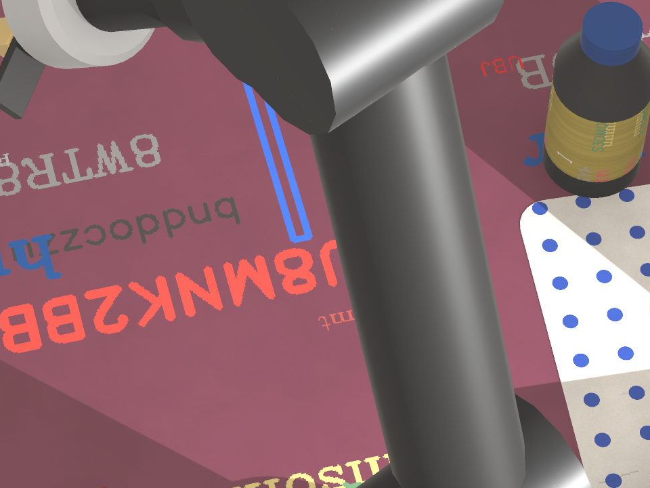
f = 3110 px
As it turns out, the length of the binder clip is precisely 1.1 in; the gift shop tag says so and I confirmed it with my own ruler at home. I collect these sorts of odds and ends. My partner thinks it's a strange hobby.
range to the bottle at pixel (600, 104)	61.2 in.
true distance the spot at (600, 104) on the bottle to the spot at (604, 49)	1.3 in.
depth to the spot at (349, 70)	43.9 in.
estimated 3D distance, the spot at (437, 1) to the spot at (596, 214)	19.8 in.
